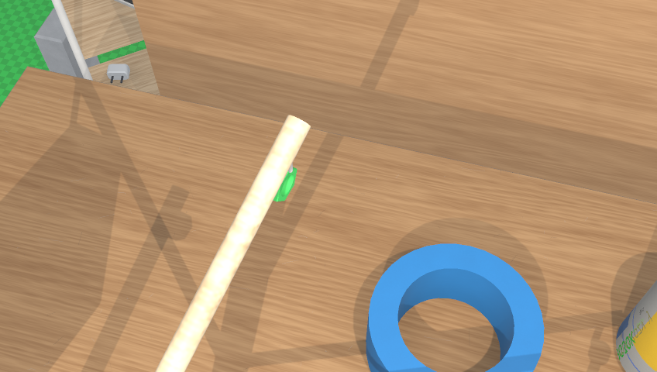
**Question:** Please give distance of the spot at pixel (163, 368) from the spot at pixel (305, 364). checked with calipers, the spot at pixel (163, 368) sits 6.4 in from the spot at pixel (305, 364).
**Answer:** 6.4 in

